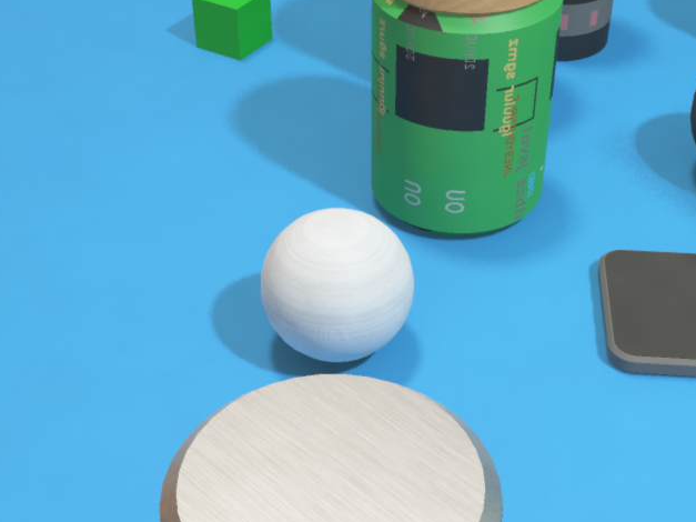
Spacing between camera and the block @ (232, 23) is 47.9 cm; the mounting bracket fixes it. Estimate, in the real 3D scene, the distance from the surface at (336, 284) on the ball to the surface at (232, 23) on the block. 20 cm
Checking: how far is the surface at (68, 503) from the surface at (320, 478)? 12.8 cm
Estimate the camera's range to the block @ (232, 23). 47.9 cm
